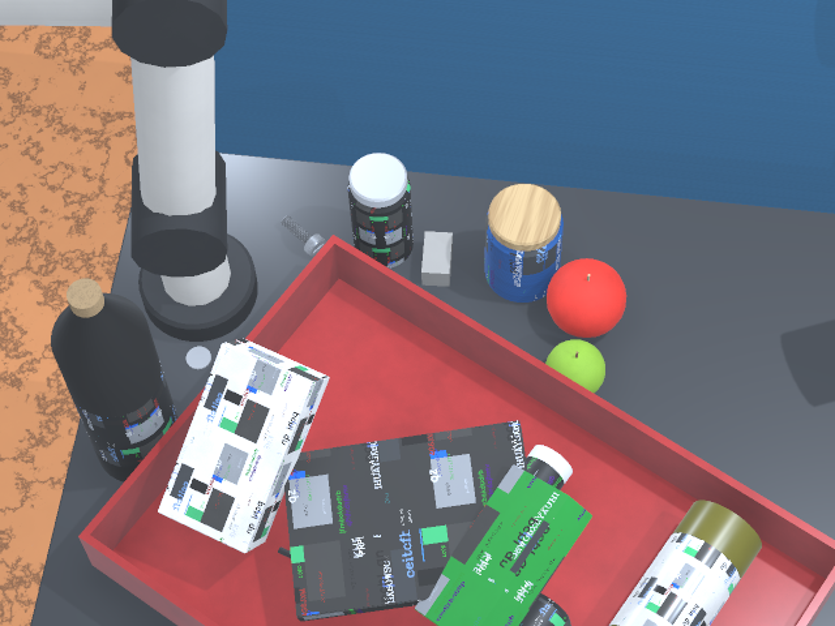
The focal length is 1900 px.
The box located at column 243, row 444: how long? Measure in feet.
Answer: 0.6 ft
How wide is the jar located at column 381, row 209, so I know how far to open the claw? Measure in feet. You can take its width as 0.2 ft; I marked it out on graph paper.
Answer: 0.2 ft
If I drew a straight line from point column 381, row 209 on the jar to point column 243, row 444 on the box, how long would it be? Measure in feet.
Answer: 0.9 ft
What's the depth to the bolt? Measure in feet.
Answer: 6.5 ft
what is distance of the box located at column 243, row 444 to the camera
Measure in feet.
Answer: 5.7 ft
